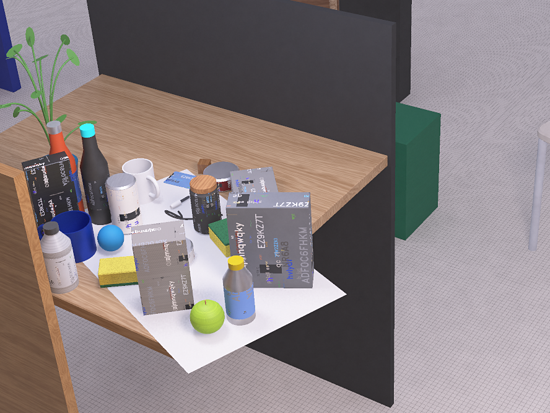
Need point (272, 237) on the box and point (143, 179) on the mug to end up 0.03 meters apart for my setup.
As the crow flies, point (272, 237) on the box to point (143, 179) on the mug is 0.45 meters.
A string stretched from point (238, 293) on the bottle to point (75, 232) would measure 0.41 meters.
